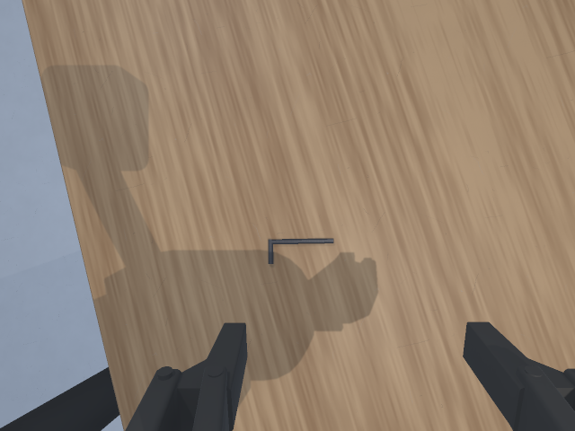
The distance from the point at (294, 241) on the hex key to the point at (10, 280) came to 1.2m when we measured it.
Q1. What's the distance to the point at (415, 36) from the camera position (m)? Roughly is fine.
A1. 0.34

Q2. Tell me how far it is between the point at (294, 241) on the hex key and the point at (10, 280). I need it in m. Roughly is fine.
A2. 1.2

